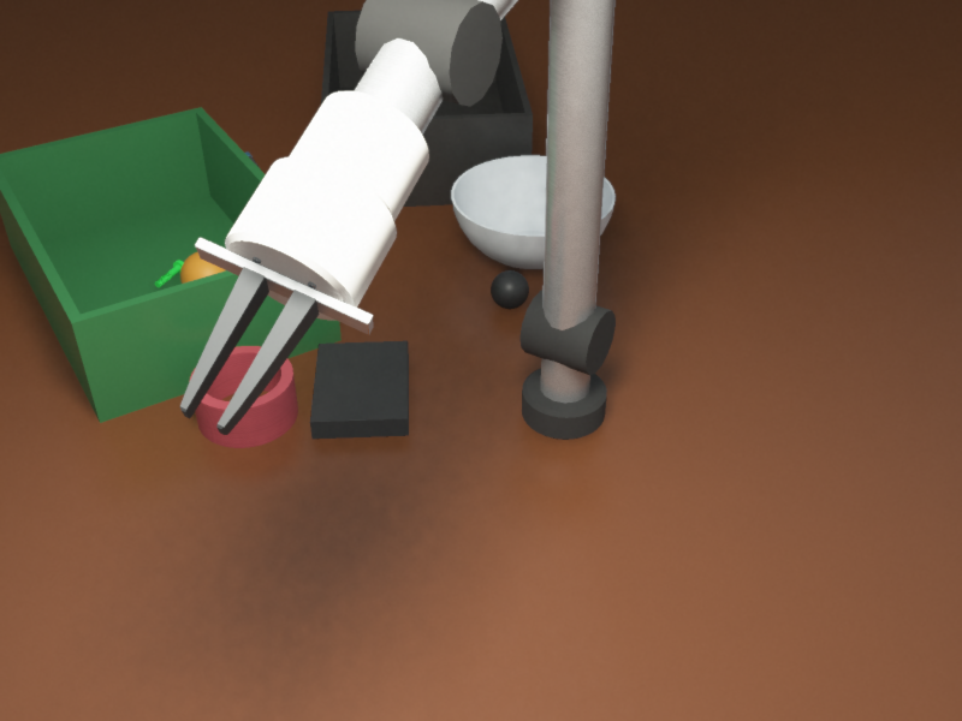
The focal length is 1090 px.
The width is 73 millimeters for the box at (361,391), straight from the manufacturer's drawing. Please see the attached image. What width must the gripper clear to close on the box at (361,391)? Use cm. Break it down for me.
True size = 7.3 cm (as stated)
No estimate is needed, so the answer is 7.3 cm.
